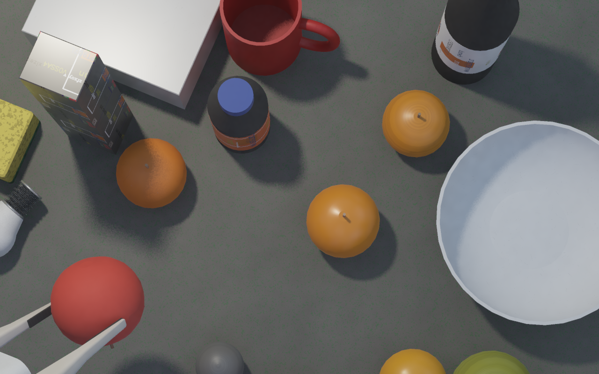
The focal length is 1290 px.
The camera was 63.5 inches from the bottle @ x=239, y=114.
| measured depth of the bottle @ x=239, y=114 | 63.5 inches |
